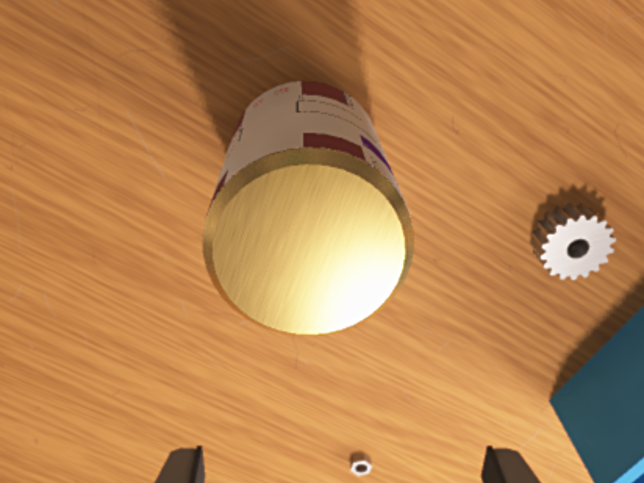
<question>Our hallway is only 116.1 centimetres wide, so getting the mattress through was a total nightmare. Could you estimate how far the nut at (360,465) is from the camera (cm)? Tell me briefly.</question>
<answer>It's 40.1 centimetres away.</answer>
